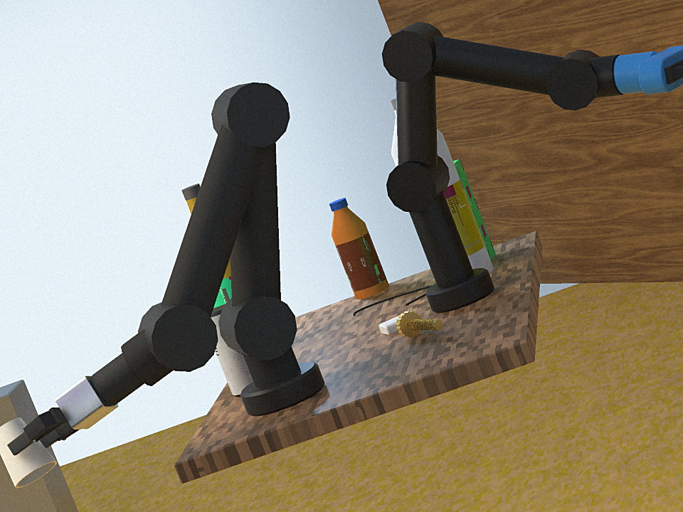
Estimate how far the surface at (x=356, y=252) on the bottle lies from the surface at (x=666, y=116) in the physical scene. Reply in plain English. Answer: Roughly 3.58 m in a straight line.
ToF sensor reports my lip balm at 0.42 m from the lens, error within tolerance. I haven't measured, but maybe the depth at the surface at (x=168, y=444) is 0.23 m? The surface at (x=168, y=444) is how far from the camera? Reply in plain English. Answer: It's 7.88 m away.
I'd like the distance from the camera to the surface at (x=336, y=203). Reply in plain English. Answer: Roughly 3.56 m from the viewpoint.
